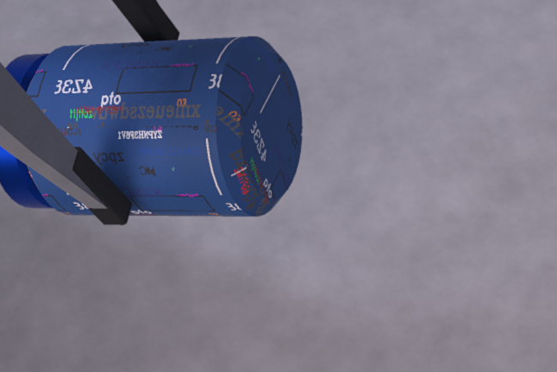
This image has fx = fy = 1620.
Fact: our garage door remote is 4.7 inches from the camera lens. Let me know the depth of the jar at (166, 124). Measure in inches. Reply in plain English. The camera is 21.9 inches from the jar at (166, 124).
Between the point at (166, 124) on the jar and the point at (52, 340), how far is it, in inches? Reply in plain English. 44.4 inches
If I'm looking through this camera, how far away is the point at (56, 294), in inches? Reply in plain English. Close to 66.1 inches.
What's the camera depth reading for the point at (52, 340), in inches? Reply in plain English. It's about 65 inches away.
